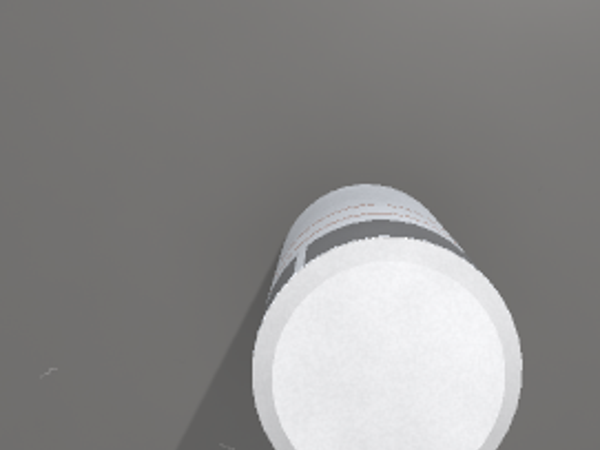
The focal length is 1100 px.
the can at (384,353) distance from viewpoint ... 21.3 cm.
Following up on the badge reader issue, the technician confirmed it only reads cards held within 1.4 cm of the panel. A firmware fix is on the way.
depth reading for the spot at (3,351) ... 35.2 cm.
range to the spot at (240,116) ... 34.2 cm.
